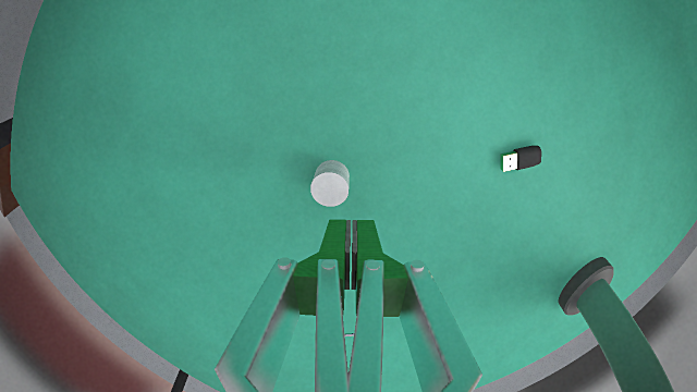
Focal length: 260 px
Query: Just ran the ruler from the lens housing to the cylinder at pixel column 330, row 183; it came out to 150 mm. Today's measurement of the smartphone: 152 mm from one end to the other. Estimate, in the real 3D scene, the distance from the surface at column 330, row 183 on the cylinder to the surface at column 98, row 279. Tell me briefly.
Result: Straight line: 410 mm.
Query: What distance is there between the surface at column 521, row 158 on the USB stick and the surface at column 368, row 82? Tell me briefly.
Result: Straight line: 113 mm.
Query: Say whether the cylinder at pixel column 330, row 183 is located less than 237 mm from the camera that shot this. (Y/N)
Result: Y.
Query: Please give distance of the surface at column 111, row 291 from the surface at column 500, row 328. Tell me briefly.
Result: It comes to 556 mm.
